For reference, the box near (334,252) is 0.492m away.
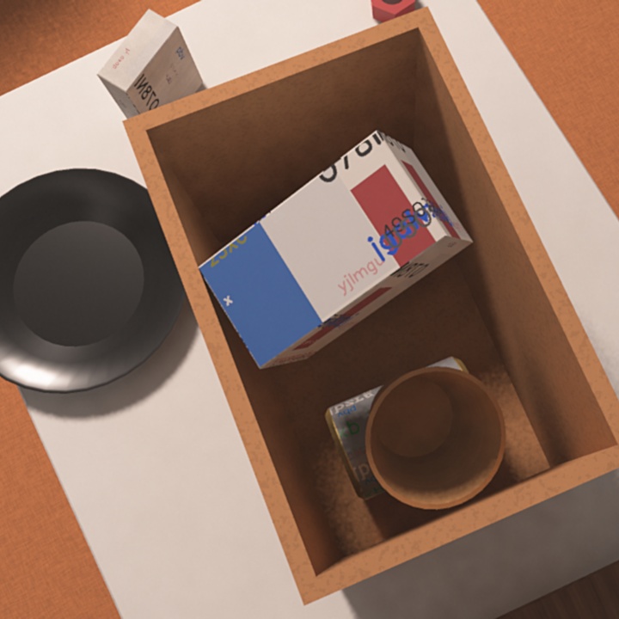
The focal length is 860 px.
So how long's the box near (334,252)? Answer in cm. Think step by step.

Depth = 49.2 cm (as stated)
Edge pixels: (231, 321), (432, 181)
Apparent span = √((432 - 231)² + (321 - 181)²) = 245 px
Physical span = depth · apparent span / focal length = 49.2 · 245 / 860 = 14.0 cm
